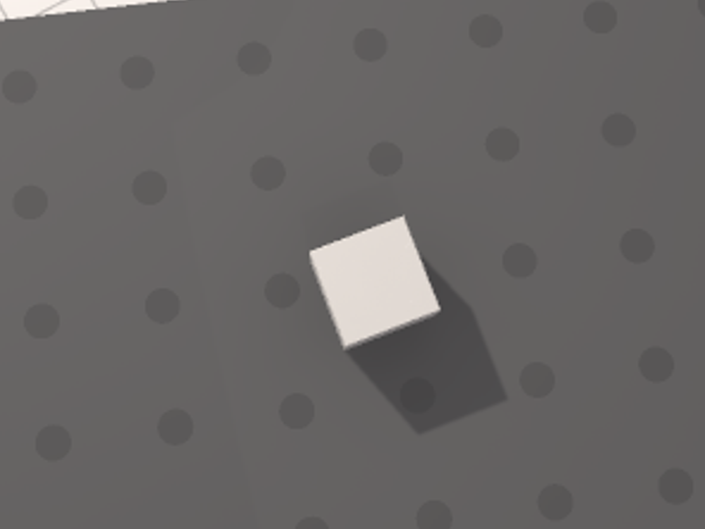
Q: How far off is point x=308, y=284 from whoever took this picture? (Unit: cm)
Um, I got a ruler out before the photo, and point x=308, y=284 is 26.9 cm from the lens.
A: 26.9 cm.
